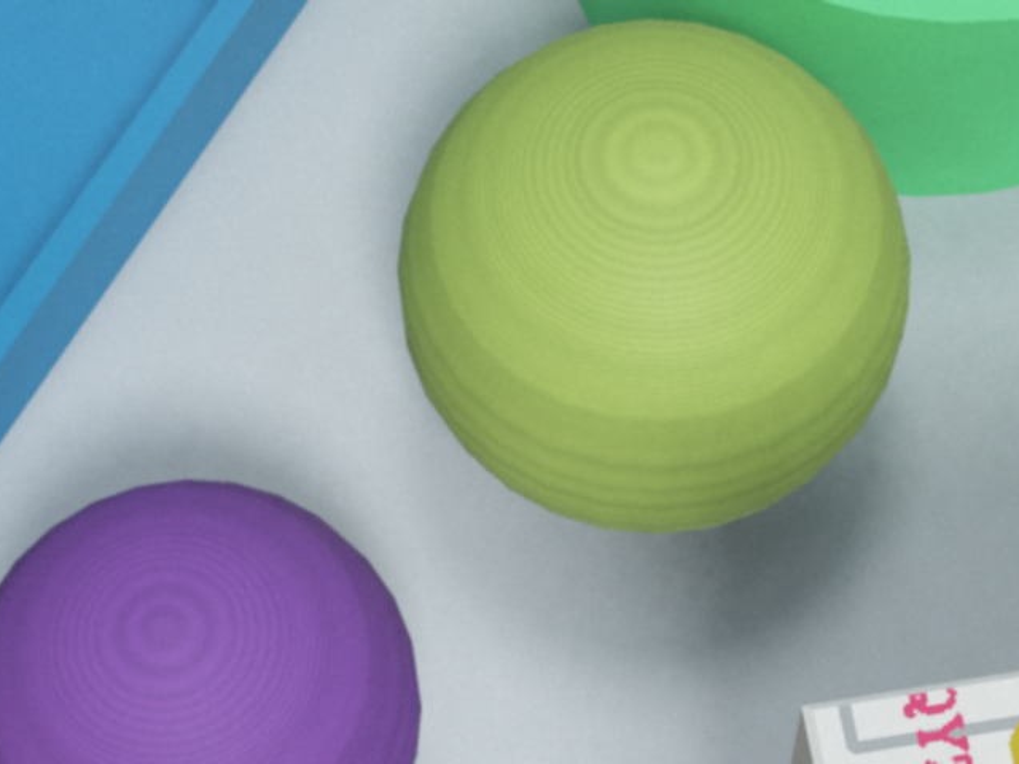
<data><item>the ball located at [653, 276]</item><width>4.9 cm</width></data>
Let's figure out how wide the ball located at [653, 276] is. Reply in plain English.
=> I'll go with the given 4.9 cm.
